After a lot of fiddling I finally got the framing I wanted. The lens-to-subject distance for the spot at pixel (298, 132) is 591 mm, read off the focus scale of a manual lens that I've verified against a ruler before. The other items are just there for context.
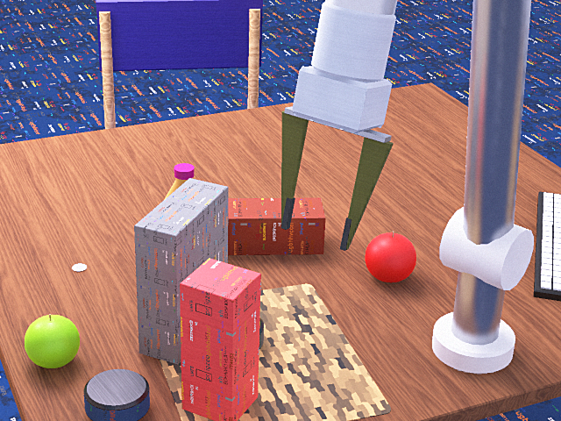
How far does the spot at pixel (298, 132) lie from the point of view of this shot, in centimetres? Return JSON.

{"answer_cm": 59.1}

